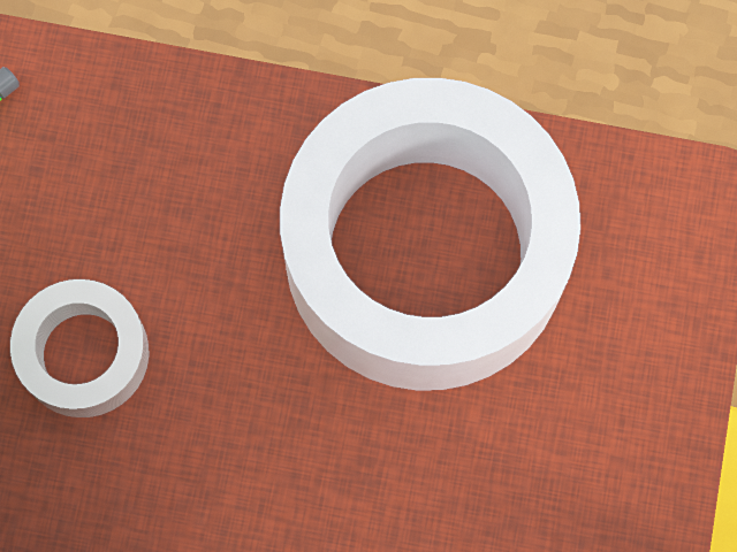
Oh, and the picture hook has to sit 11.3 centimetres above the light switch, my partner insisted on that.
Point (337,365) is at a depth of 68.6 centimetres.
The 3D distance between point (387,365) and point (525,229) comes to 7.9 centimetres.
